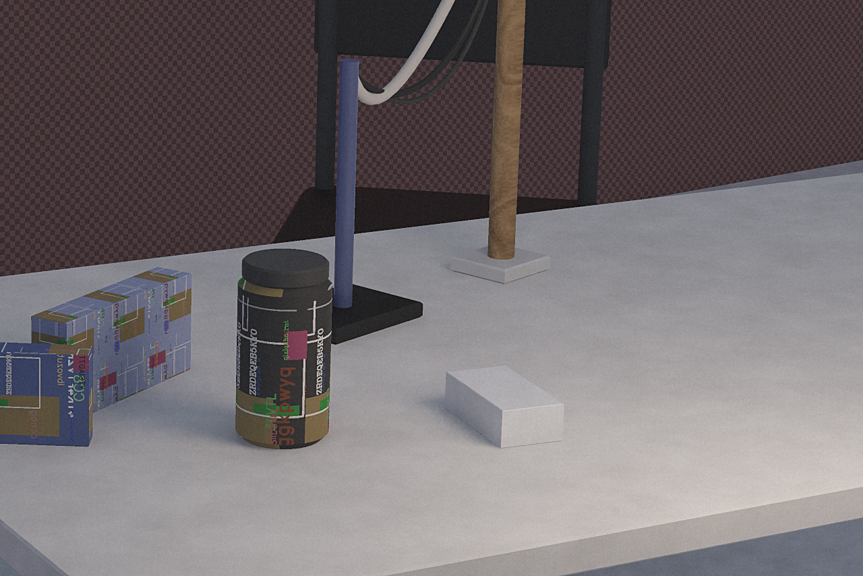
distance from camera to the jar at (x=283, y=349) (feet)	7.7
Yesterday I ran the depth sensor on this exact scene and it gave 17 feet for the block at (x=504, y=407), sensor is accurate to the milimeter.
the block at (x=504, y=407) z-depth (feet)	17
